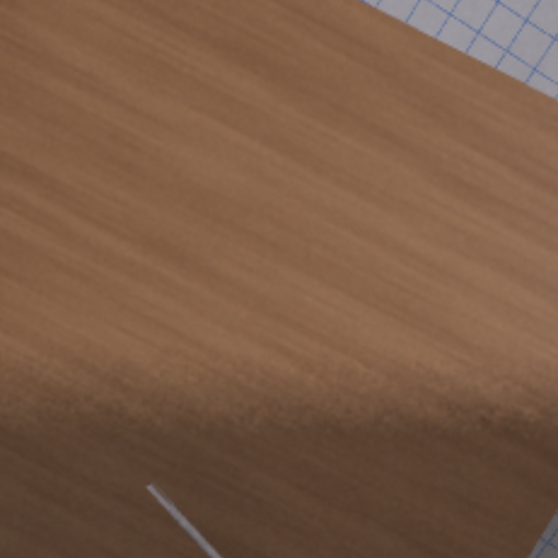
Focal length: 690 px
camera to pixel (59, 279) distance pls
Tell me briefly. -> Pixel (59, 279) sits about 23.5 centimetres away.
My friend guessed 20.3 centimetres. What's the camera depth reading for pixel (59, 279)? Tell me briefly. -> Roughly 23.5 centimetres from the viewpoint.
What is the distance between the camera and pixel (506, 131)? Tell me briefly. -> It's roughly 21.2 centimetres from the lens.
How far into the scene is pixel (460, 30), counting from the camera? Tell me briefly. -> Depth: 21.4 centimetres.
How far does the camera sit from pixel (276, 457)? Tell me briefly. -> Roughly 22.8 centimetres.
